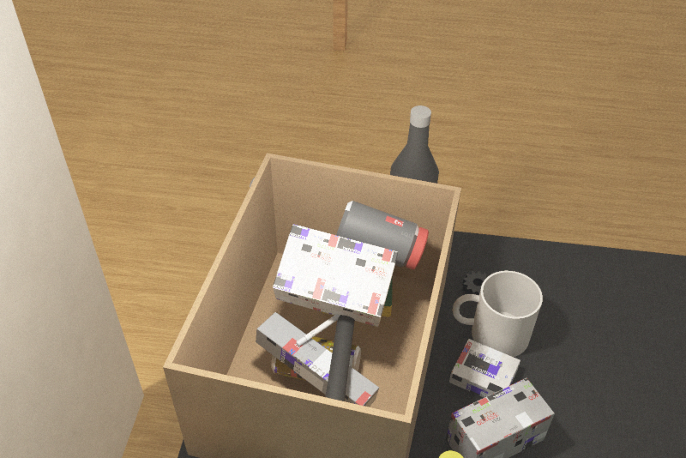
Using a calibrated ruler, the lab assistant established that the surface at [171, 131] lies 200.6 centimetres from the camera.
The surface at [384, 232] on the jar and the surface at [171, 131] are 130.5 centimetres apart.
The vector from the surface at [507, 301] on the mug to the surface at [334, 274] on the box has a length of 23.7 centimetres.
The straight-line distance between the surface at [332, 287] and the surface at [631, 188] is 131.1 centimetres.
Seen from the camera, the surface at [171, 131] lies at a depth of 200.6 centimetres.
